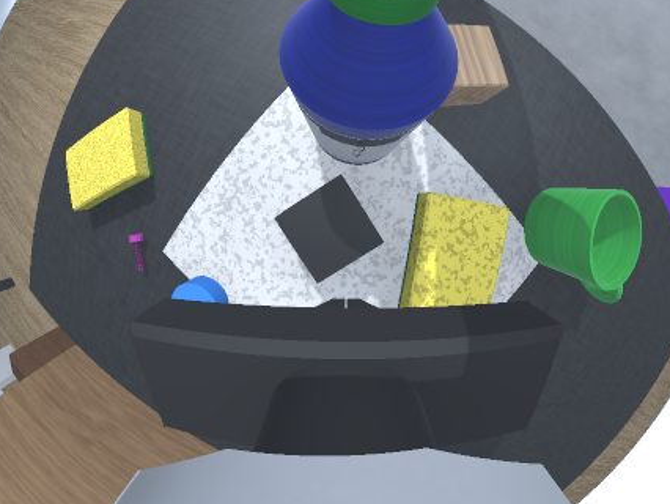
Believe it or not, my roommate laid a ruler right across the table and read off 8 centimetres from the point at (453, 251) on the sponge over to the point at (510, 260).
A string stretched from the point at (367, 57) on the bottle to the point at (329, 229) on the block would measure 11 centimetres.
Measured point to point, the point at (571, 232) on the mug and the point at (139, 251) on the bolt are 36 centimetres apart.
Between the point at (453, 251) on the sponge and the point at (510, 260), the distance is 8 centimetres.
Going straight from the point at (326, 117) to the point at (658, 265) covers 48 centimetres.
